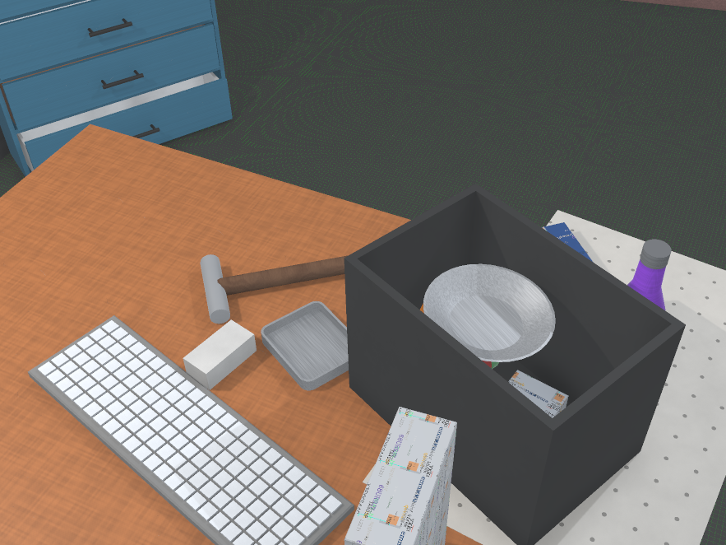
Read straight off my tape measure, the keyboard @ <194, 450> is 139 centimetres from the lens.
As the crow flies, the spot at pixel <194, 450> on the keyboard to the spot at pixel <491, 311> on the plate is 51 centimetres.
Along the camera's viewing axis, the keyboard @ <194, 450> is 139 centimetres out.
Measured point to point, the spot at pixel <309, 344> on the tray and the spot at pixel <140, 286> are 36 centimetres apart.
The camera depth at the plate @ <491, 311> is 135 centimetres.
